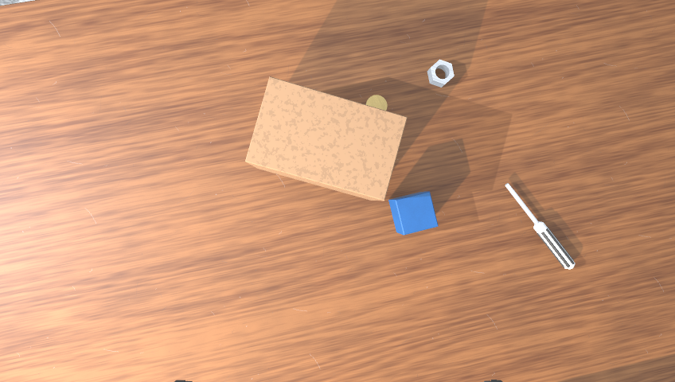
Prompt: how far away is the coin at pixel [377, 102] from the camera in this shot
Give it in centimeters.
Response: 47.1 cm

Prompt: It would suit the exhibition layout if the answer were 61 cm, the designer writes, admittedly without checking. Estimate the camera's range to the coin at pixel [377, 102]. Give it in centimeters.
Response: 47.1 cm

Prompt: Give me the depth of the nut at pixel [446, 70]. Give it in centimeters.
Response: 47.2 cm

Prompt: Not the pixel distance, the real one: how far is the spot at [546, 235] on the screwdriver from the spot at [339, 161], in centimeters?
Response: 27.1 cm

